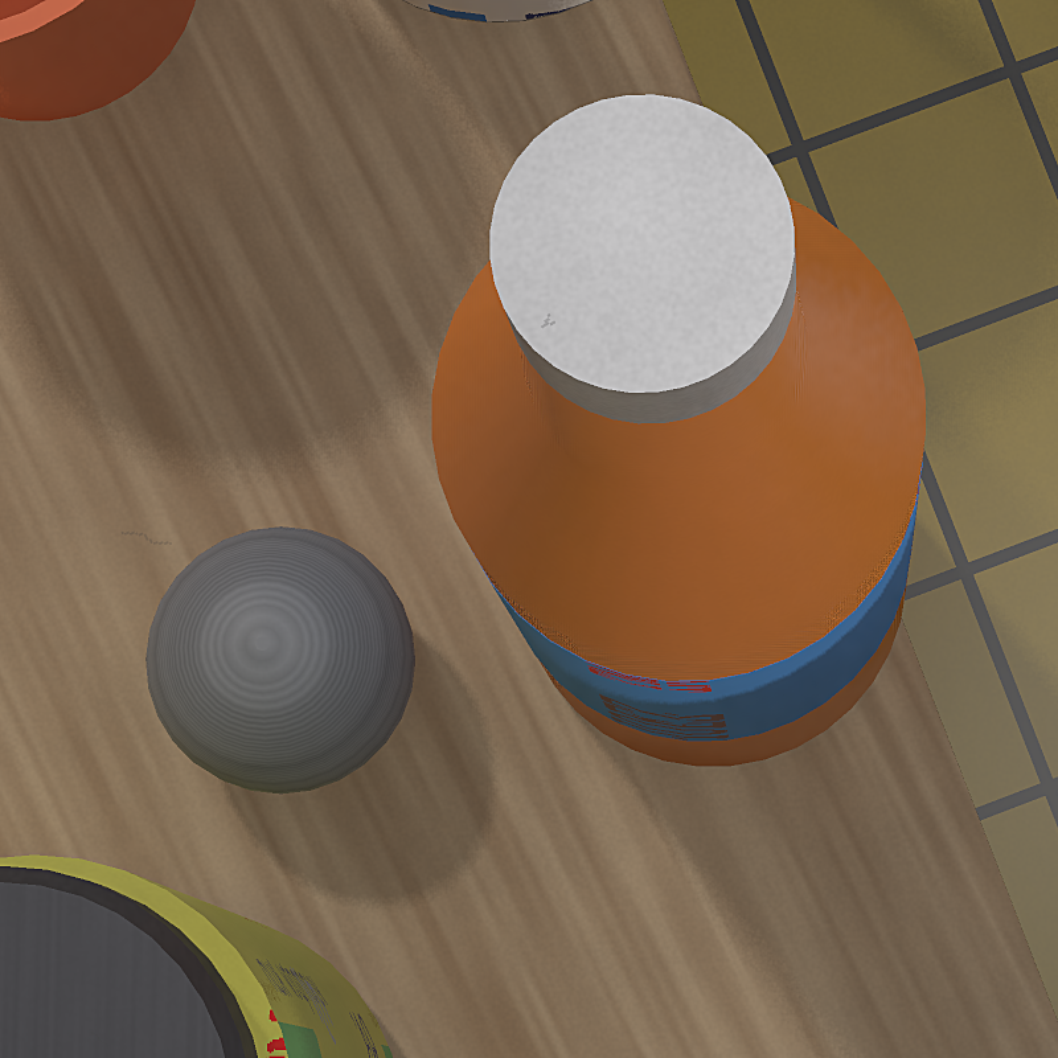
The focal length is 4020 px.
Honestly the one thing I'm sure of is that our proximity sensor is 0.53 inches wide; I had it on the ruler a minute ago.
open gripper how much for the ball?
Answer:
Around 1.5 inches, I'd say.
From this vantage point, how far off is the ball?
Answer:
Roughly 22.9 inches.
